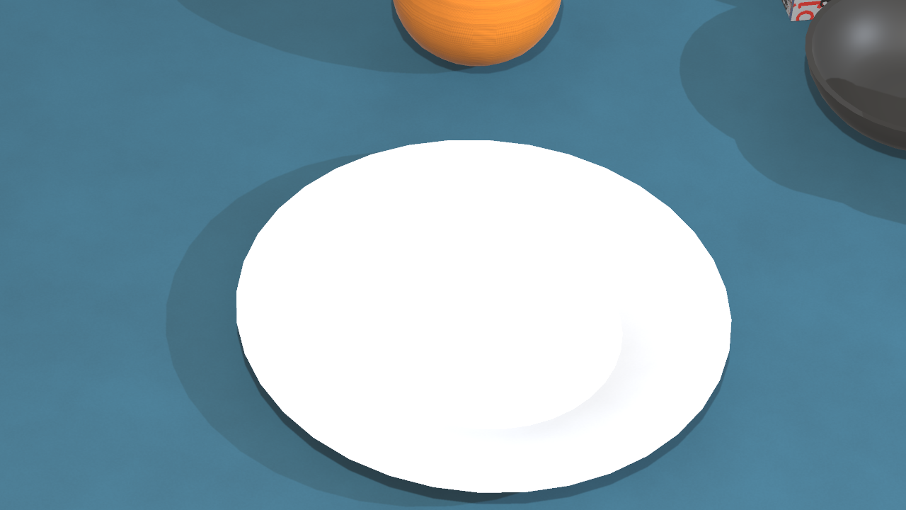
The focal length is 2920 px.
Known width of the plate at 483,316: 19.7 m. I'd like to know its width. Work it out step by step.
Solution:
19.7 m can't be right, so I'll go by the picture.
Distance ≈ 116.2 cm
Opposite edges: (236, 316), (730, 316)
Apparent span = 730 - 236 = 494 px
Physical span = distance × apparent span / focal length = 116.2 × 494 / 2920 = 19.7 cm
